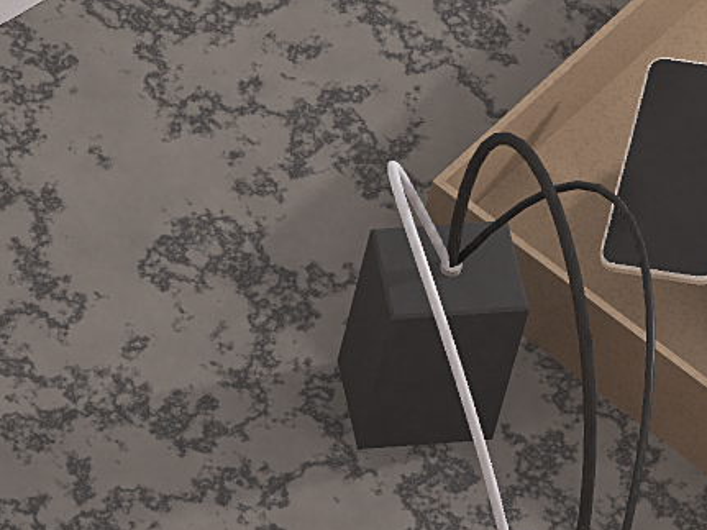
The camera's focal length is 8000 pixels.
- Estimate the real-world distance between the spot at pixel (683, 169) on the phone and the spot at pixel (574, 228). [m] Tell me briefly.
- About 0.09 m, straight-line.
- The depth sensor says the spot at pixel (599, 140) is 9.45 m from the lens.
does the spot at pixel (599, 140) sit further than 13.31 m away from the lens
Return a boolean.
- False
